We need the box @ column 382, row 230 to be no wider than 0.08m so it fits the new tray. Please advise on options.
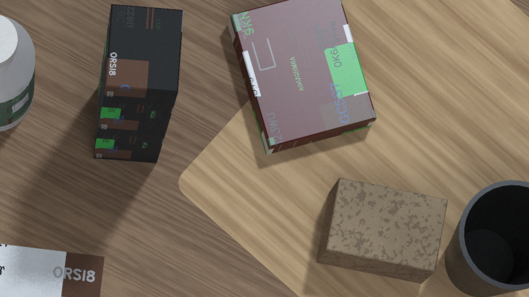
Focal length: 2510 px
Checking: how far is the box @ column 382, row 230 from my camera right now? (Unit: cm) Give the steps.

True size ~ 7.3 cm
Endpoints: (324, 219), (440, 242)
Size in pixels = sqrt((440 - 324)**2 + (242 - 219)**2) = 118 px
Distance from the camera = focal length * true size / size in pixels = 2510 * 7.3 / 118 = 155.3 cm
